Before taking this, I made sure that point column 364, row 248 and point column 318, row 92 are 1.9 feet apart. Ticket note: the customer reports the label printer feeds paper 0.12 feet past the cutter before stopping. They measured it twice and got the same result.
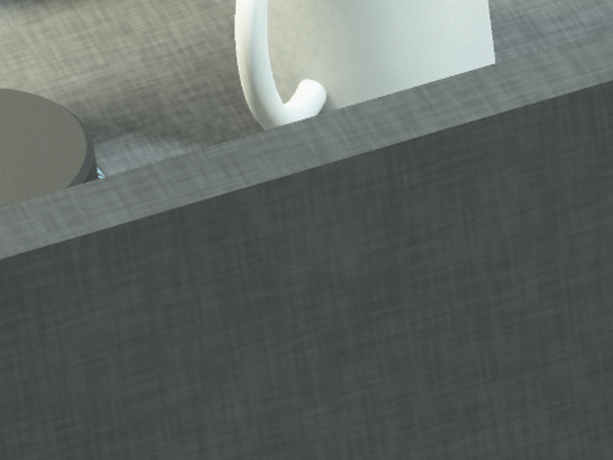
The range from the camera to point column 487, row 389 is 5.7 feet.
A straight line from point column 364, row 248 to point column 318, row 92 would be 1.9 feet long.
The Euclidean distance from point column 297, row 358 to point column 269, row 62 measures 1.8 feet.
